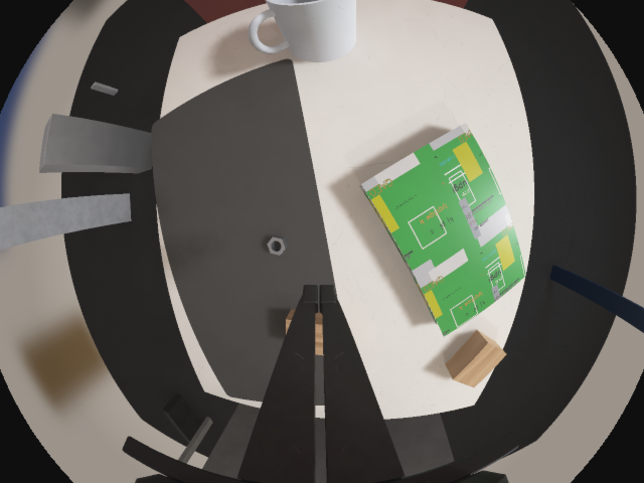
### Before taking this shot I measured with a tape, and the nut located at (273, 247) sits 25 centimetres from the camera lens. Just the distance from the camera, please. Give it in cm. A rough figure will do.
25 centimetres

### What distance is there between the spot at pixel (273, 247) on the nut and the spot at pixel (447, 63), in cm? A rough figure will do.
34 centimetres

